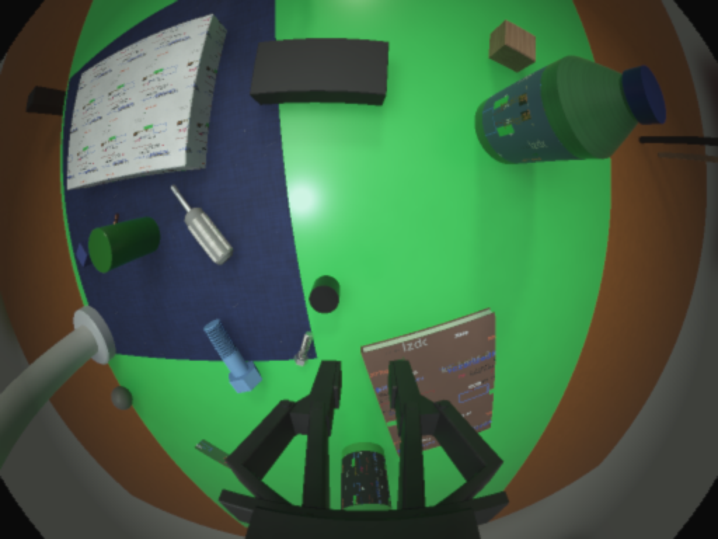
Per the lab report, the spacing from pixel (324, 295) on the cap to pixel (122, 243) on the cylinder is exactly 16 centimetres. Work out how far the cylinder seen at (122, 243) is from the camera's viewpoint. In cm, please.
It's 13.1 centimetres away.

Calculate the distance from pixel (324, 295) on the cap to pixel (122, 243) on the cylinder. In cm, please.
16 centimetres

